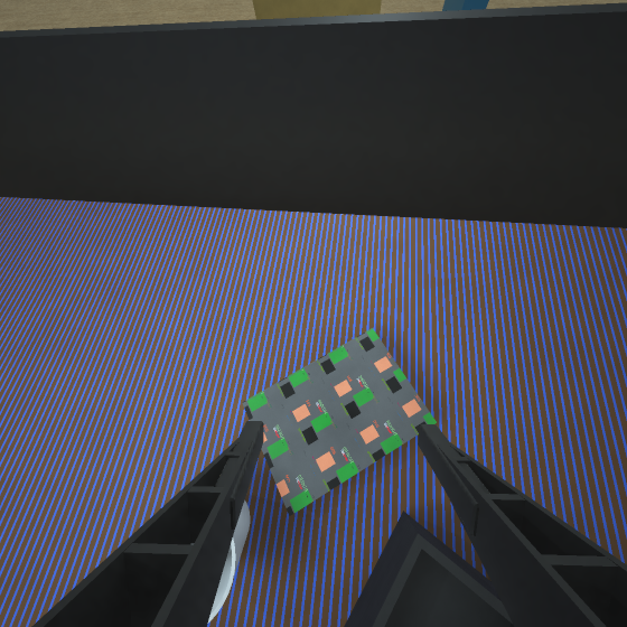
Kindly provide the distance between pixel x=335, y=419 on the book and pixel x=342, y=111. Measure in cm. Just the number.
51.9
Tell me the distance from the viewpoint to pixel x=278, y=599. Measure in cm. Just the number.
25.6
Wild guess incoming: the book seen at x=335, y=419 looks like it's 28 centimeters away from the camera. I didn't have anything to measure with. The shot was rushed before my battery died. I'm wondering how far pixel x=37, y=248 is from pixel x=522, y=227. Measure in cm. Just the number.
80.5
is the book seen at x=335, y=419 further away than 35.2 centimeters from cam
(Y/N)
N.
